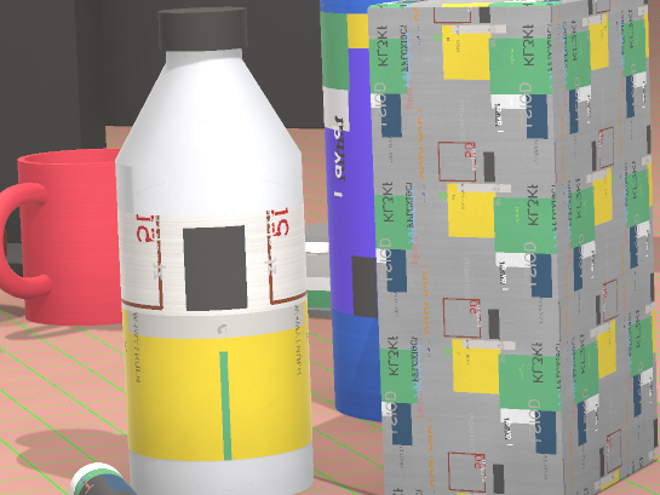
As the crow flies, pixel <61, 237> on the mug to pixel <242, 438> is 40.9 cm.
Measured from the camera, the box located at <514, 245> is 100.5 cm away.
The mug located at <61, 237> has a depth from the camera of 143.2 cm.
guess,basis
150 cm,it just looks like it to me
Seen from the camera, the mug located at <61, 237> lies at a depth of 143.2 cm.
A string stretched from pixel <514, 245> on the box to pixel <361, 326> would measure 18.2 cm.
